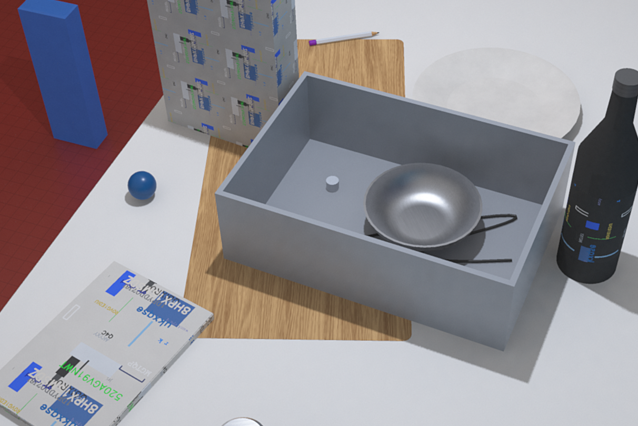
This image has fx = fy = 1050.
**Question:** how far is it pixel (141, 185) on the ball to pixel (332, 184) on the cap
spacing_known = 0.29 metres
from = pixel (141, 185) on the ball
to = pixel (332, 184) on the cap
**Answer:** 0.29 metres

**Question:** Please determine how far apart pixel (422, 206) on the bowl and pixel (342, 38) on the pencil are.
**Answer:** 0.45 metres

